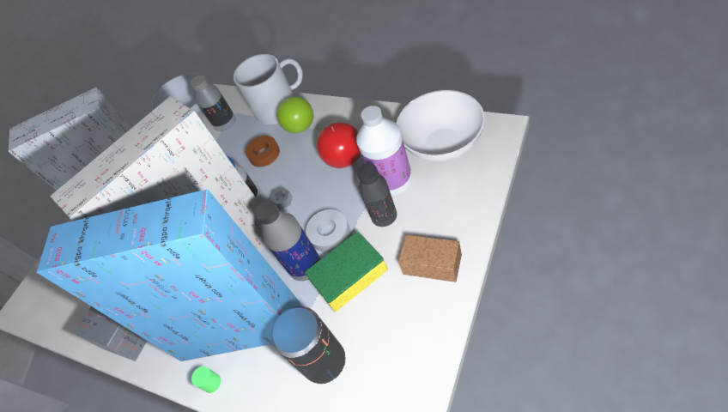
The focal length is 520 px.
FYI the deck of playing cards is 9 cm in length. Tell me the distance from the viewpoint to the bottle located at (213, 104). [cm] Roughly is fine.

101 cm

